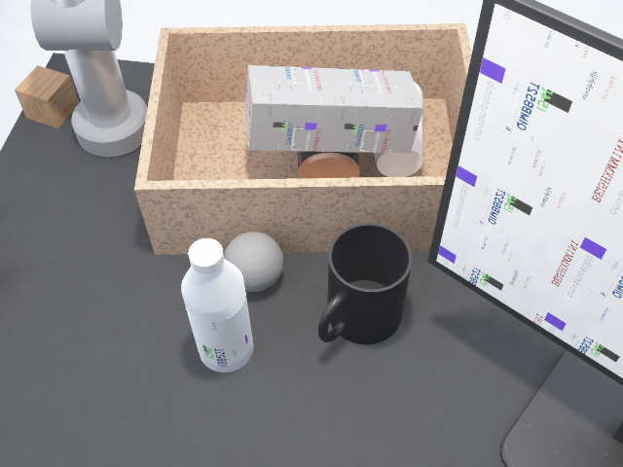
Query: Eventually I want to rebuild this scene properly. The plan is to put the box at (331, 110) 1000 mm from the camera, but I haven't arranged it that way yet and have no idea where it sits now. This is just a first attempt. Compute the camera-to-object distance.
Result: about 796 mm
